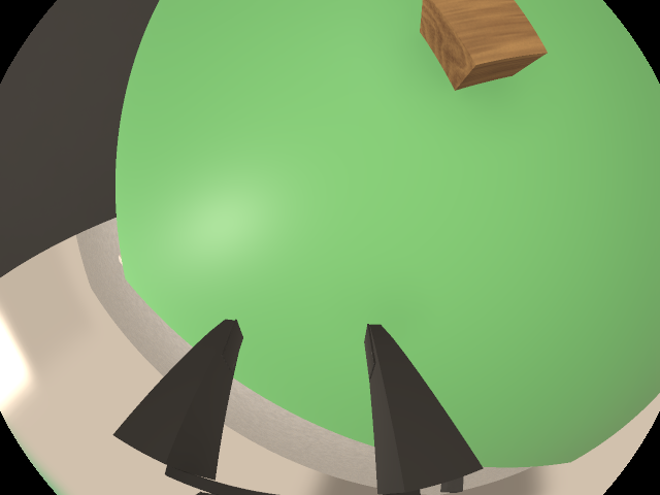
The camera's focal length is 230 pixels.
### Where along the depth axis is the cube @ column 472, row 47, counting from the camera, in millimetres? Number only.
48

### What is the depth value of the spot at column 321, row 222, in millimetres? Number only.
134

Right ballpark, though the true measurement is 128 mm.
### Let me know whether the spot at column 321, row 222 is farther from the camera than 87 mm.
Yes.

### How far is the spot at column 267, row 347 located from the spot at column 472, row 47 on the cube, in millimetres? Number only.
239

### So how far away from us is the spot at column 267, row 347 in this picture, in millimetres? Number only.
191

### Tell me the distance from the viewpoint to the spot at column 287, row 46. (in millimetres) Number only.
92

